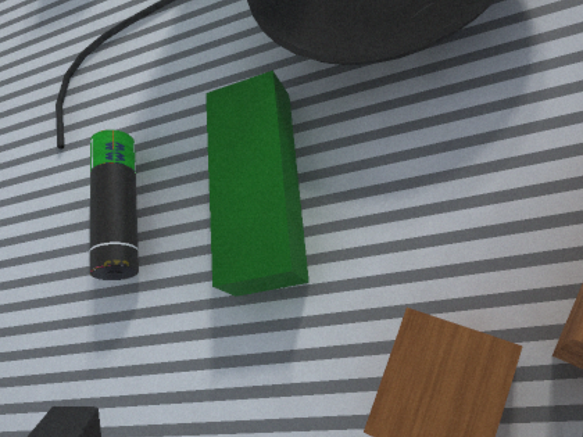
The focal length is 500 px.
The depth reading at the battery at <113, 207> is 0.223 m.
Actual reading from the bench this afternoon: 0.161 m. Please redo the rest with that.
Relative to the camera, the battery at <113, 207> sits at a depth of 0.161 m.
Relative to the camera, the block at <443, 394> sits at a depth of 0.094 m.
